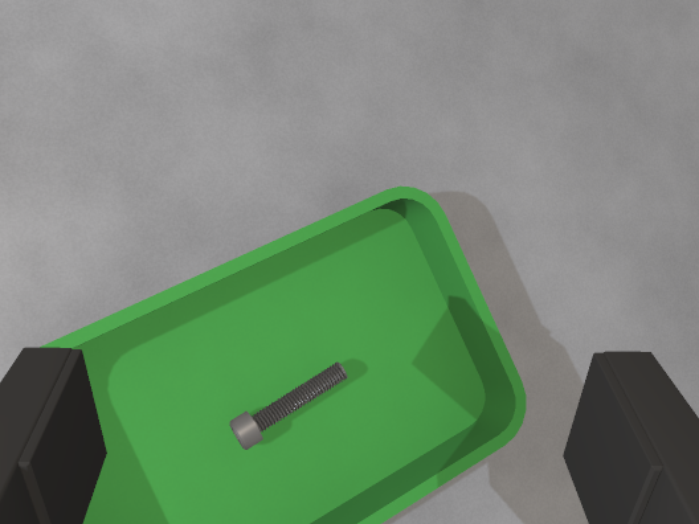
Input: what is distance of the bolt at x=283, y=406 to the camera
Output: Roughly 0.19 m
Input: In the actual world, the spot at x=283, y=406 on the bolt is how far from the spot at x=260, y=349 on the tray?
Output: Roughly 0.018 m
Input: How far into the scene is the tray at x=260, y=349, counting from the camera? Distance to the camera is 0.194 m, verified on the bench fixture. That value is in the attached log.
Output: 0.194 m
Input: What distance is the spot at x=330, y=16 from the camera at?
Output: Roughly 0.214 m
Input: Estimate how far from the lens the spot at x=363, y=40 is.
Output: Roughly 0.217 m
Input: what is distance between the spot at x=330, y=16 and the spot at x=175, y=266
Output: Roughly 0.095 m
